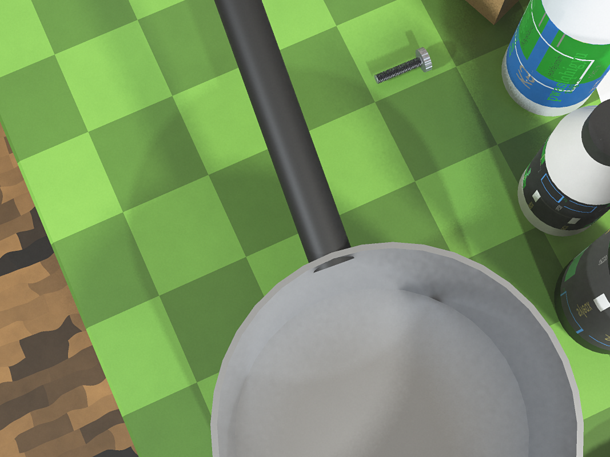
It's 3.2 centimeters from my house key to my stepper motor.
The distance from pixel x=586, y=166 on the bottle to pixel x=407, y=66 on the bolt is 14.4 centimeters.
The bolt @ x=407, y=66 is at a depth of 60.8 centimeters.
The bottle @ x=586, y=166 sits 50.3 centimeters from the camera.
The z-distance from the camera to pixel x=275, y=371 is 57.1 centimeters.
